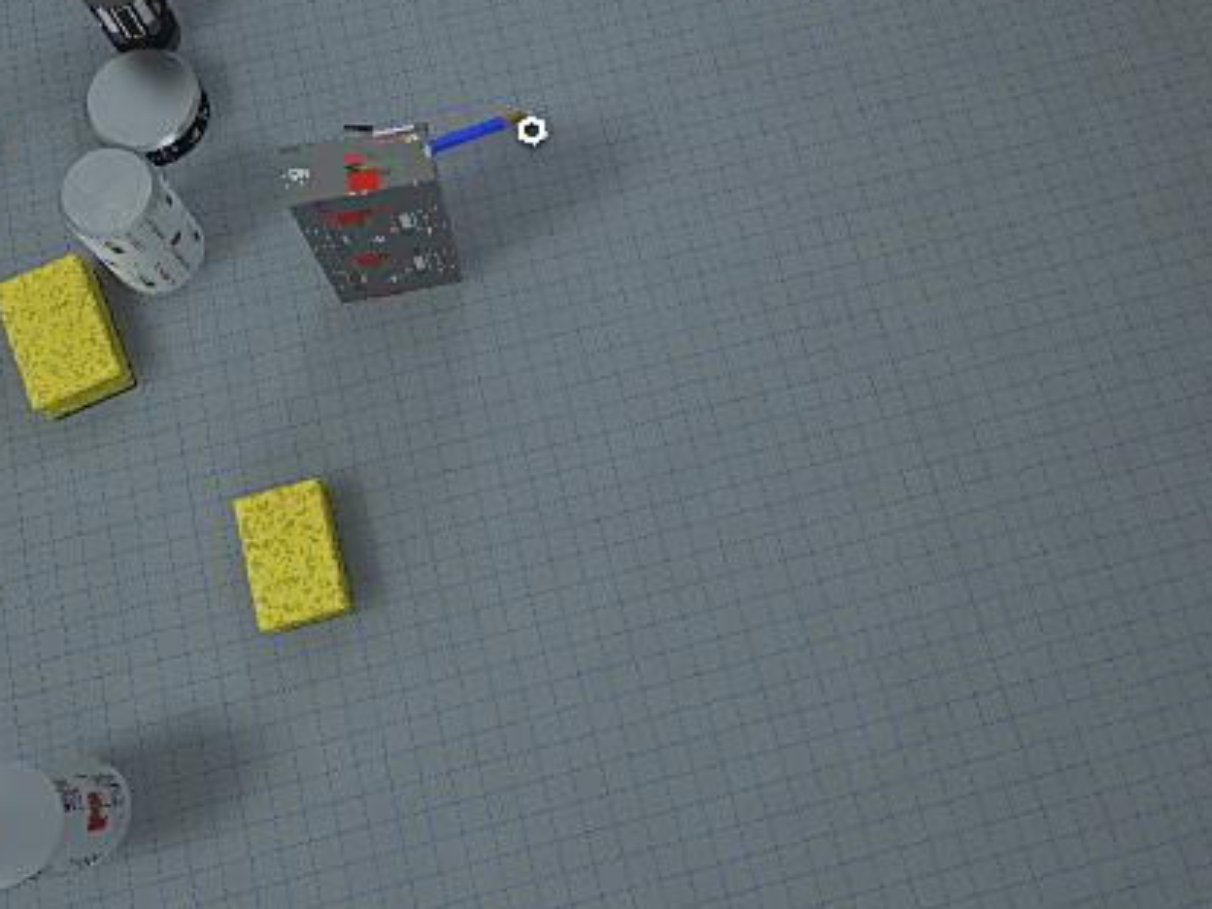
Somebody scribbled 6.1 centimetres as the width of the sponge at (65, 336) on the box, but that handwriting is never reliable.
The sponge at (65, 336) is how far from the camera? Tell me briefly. About 94.8 centimetres from the camera.
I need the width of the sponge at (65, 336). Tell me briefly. 6.8 centimetres or so.
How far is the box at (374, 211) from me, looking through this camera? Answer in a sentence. I'd estimate 84.5 centimetres.
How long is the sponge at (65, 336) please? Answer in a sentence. It's 10.2 centimetres long.
